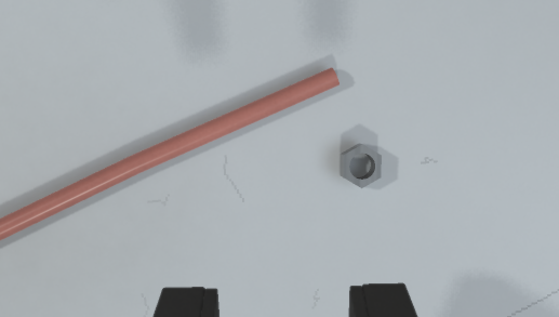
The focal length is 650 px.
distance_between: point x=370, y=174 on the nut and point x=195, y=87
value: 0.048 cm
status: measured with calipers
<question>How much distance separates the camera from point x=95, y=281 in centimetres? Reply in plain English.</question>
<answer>It's roughly 16.4 cm from the lens.</answer>
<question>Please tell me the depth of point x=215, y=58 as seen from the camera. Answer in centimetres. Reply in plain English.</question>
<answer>I'd say 16.2 cm.</answer>
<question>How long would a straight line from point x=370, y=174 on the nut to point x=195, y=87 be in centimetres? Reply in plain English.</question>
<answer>0.048 cm can't be right. It looks like about 4.9 cm.</answer>
